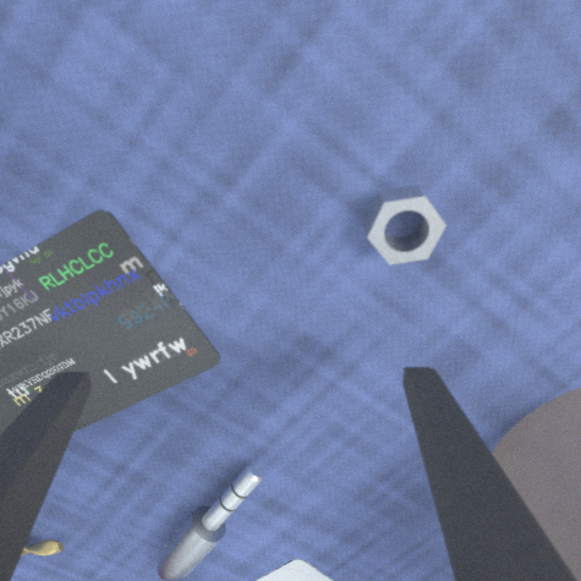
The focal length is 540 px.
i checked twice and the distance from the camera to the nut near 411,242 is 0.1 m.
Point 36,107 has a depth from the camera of 0.091 m.
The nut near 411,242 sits 0.1 m from the camera.
